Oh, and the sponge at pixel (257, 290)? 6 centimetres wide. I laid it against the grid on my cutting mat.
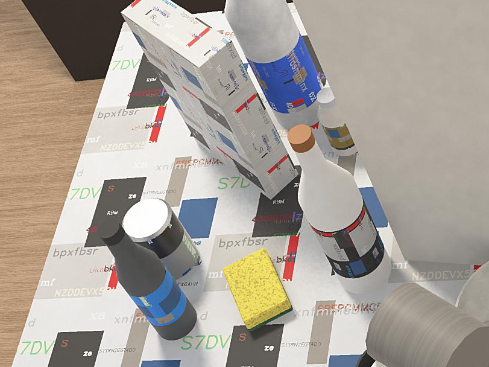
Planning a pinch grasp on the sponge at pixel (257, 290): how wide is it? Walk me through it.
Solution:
Physical size = 6.0 cm, as given
Answer: 6.0 cm
